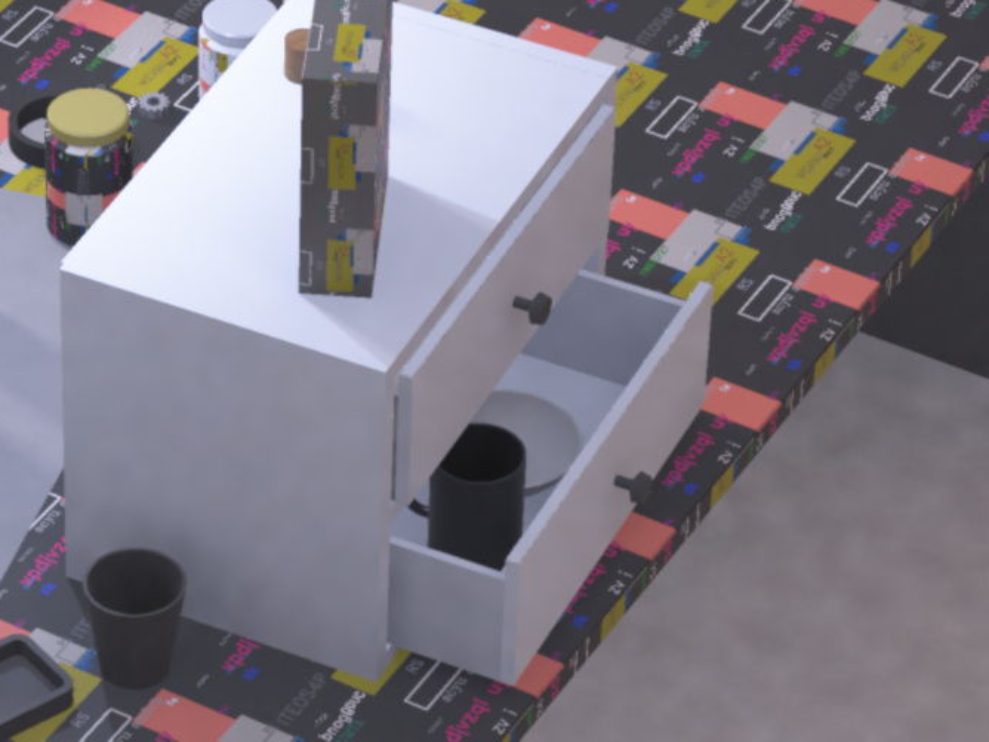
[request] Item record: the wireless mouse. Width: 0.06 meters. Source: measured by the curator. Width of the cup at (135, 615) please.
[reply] approximately 0.07 meters
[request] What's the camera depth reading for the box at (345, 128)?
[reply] approximately 3.92 meters
